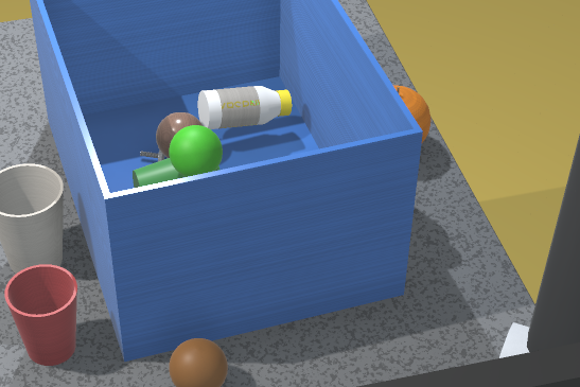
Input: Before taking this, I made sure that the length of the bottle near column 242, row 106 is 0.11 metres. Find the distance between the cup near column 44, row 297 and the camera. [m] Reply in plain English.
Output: The camera is 1.27 metres from the cup near column 44, row 297.
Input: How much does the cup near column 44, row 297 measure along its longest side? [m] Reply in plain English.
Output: 0.1 metres end to end.
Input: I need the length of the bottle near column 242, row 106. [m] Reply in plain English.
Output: 0.11 metres.
